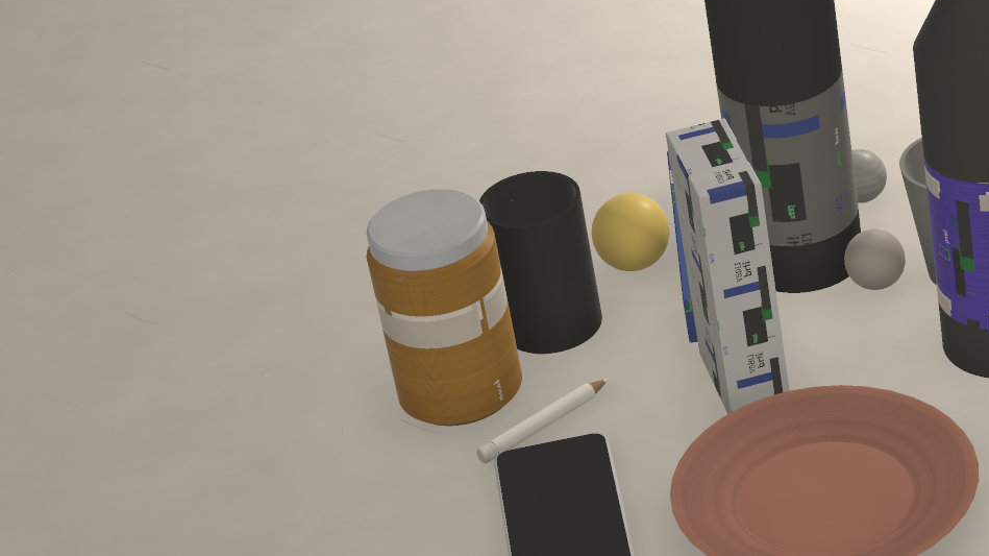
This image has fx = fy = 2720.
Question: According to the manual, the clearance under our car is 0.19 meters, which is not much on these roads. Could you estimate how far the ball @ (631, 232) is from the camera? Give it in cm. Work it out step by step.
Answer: Real size ≈ 5.5 cm
Edge pixels: (596, 249), (664, 215)
Size in pixels = √((664 − 596)² + (249 − 215)²) = 76 px
Depth = focal length × real size / size in pixels = 2720 × 5.5 / 76 = 196.8 cm
